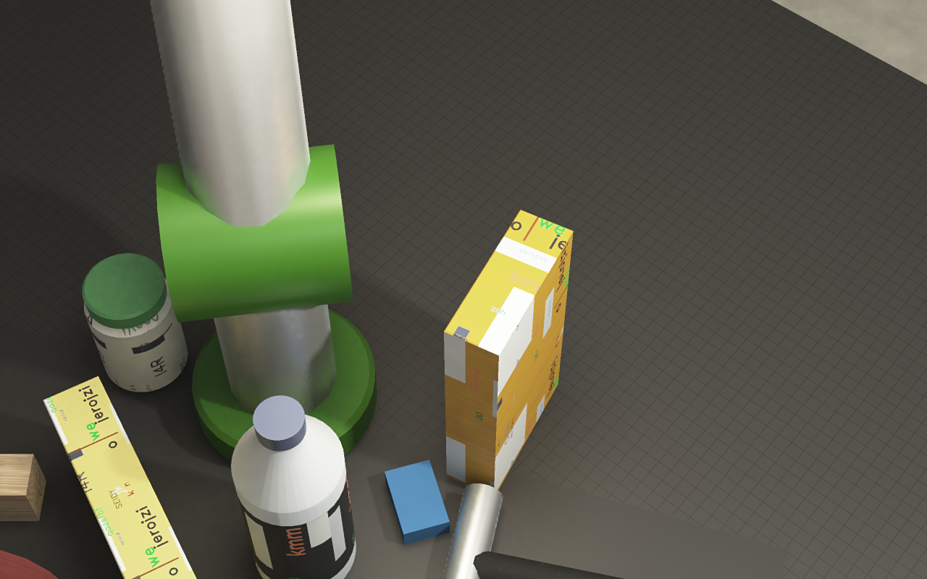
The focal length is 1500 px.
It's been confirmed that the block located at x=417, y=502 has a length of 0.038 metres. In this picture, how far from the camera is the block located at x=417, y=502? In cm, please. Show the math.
True span ≈ 3.8 cm, as given
Endpoints: (406, 466), (428, 537)
Span in the image = sqrt((428 - 406)^2 + (537 - 466)^2) = 74 px
Depth = focal length * true span / span in the image = 1500 * 3.8 / 74 = 77.0 cm
